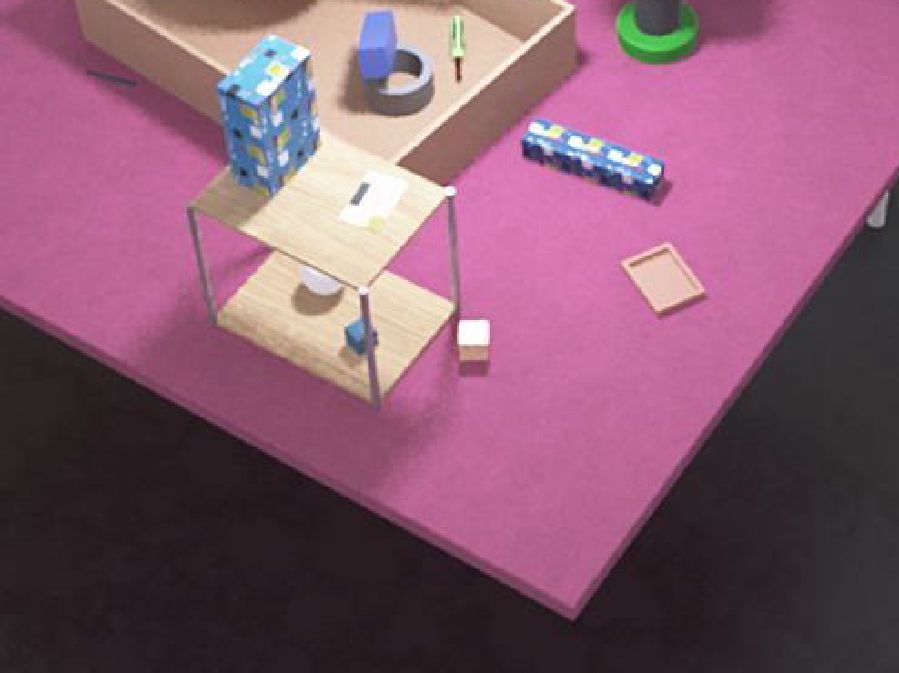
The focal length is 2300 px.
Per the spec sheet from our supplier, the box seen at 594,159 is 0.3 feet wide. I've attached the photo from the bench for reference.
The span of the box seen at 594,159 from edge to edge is 0.3 feet.
